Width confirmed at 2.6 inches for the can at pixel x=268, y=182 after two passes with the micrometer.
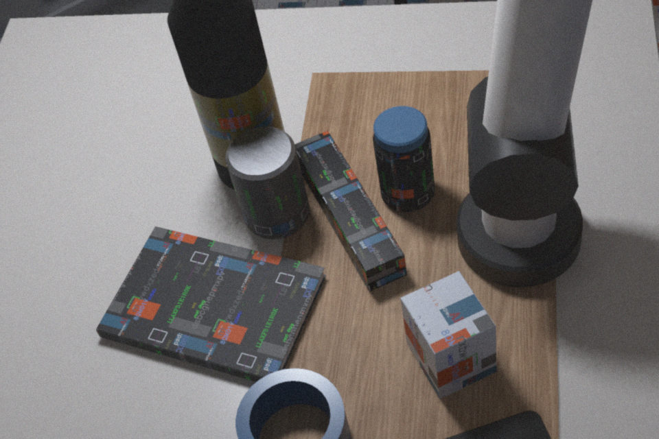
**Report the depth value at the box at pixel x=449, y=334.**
Roughly 34.8 inches

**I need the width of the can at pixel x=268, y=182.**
2.6 inches

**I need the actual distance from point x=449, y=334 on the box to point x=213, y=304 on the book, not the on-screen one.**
Roughly 9.9 inches

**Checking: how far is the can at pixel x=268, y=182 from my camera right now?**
Roughly 39.2 inches

